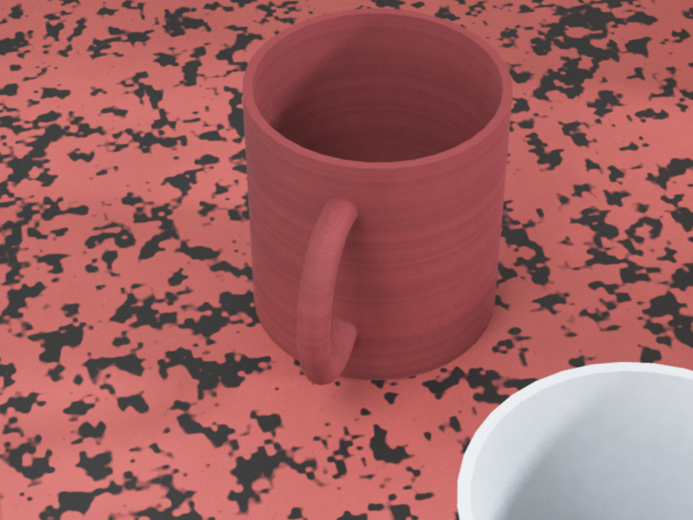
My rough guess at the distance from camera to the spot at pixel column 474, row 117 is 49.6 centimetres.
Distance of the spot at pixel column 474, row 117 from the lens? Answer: 53.4 centimetres
